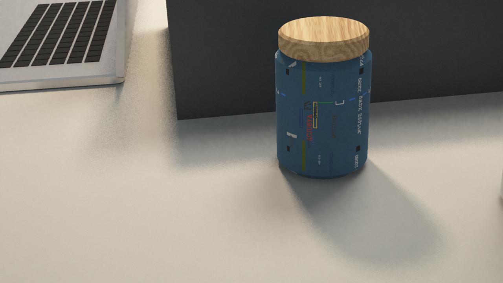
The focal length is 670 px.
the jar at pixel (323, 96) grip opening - 0.07 m
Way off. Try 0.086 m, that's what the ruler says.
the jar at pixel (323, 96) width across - 0.086 m
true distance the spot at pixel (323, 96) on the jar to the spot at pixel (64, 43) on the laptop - 0.527 m
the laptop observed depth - 0.981 m
